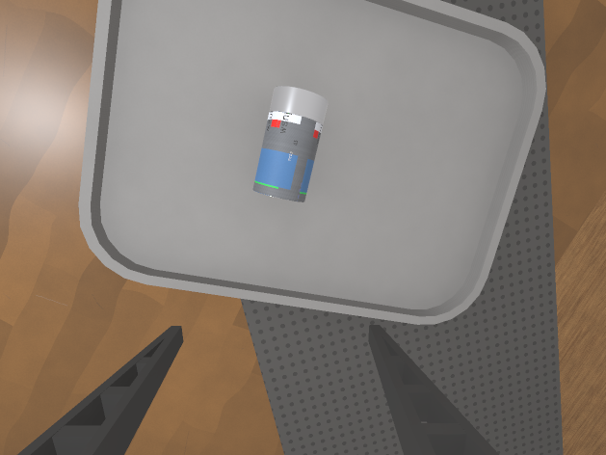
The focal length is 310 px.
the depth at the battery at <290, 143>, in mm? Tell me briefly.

173 mm or so.

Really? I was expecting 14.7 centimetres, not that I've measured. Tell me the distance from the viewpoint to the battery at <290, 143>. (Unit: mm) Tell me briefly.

Roughly 173 mm.

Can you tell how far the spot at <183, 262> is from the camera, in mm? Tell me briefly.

The depth is 211 mm.

